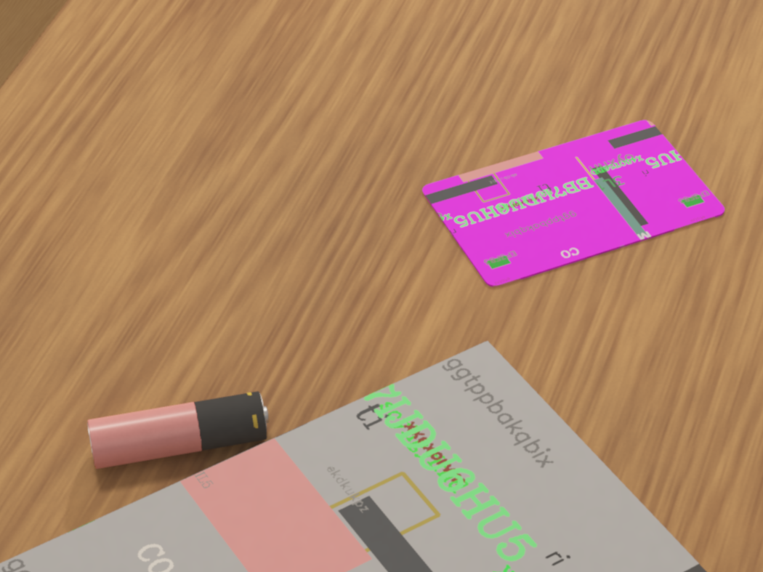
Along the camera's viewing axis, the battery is 633 millimeters out.
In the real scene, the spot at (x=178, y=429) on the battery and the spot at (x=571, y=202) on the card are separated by 163 millimeters, point to point.
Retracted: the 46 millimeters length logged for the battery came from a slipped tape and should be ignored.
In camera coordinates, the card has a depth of 725 millimeters.
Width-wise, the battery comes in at 14 millimeters.
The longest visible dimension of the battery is 50 millimeters.
